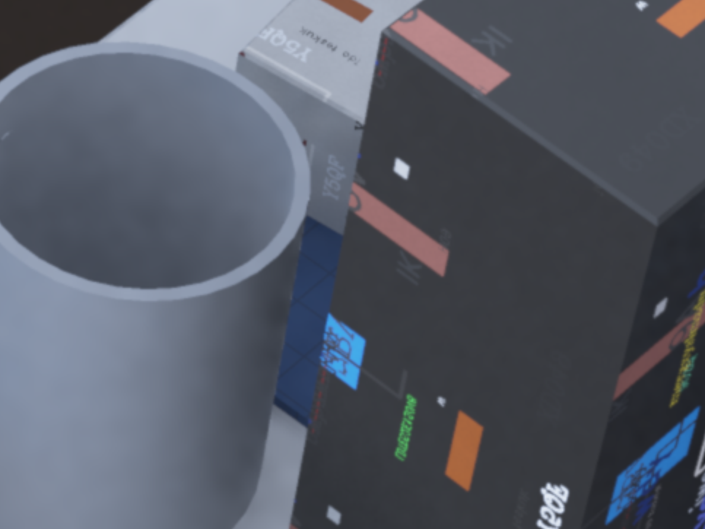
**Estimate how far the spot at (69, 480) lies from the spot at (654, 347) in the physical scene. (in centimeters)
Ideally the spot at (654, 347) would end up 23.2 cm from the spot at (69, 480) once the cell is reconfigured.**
19.4 cm

